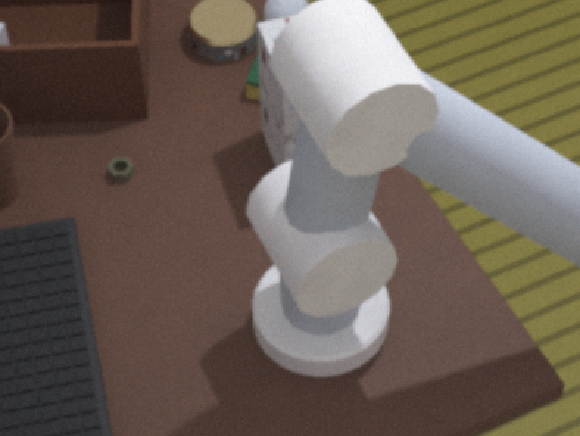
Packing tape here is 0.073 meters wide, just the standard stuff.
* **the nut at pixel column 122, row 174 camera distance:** 1.7 meters
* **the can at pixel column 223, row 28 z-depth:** 1.8 meters
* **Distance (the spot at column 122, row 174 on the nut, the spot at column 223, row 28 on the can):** 0.2 meters
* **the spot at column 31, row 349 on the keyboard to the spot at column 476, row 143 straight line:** 0.5 meters
